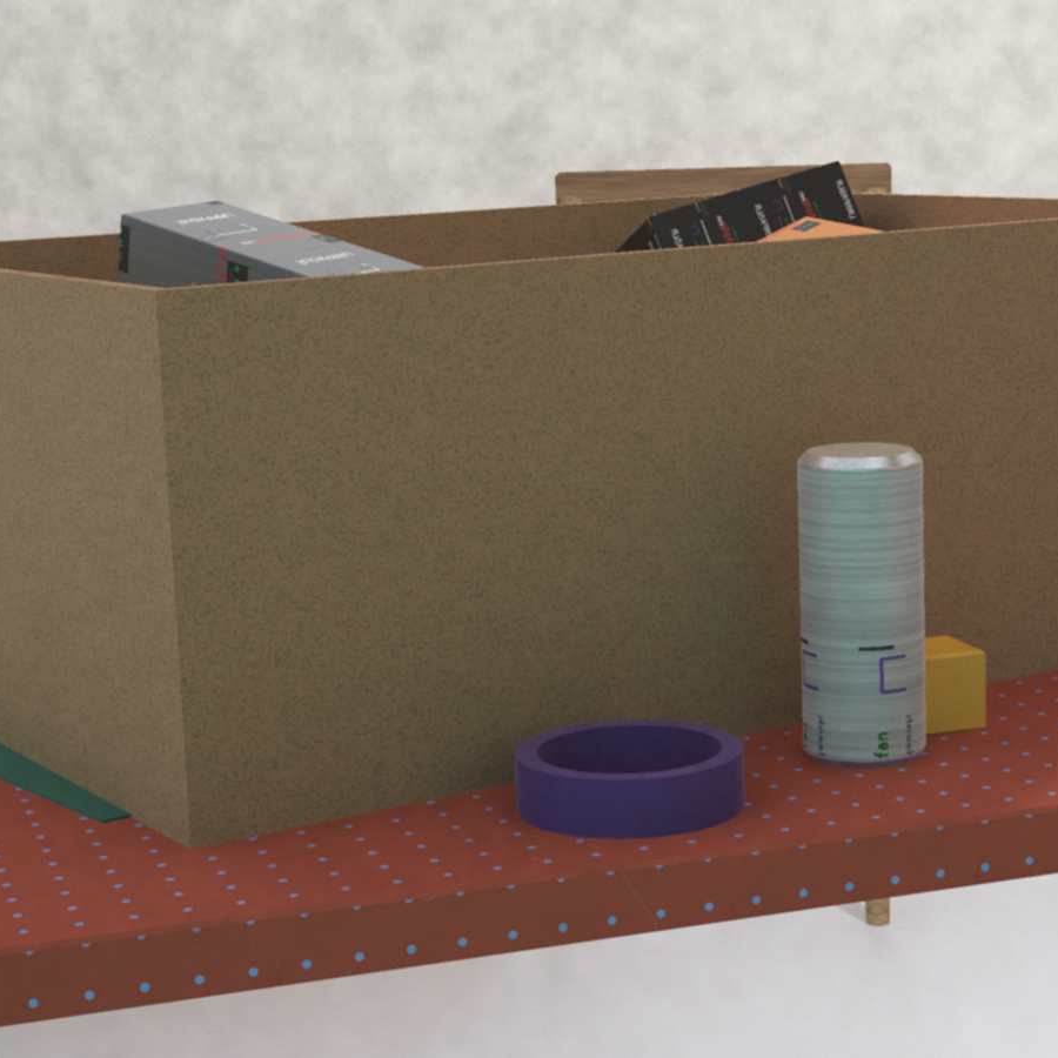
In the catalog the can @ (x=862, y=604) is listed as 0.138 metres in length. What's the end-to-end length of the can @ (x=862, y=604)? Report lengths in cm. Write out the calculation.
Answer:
Physical span ≈ 13.8 cm (given)
There's nothing to calculate: the length is 13.8 cm.
